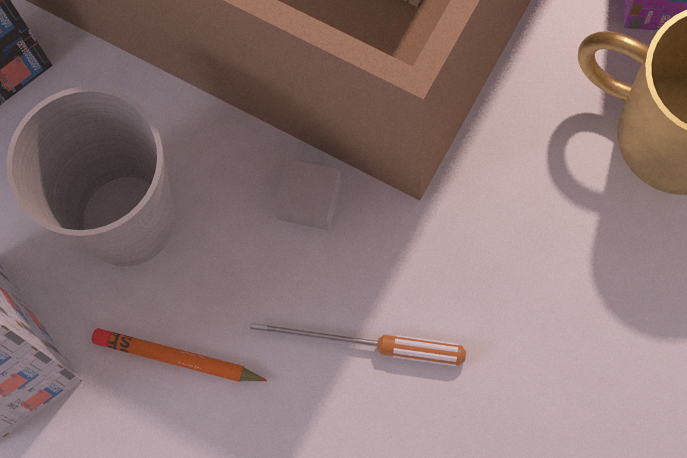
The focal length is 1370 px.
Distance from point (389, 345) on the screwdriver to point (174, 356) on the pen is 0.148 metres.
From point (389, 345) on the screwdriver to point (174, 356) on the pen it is 0.148 metres.
